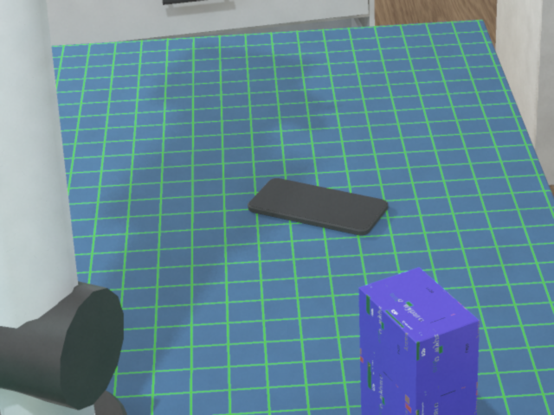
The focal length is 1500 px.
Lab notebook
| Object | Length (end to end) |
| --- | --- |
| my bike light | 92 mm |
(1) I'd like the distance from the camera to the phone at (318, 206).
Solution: Estimated at 1710 mm.
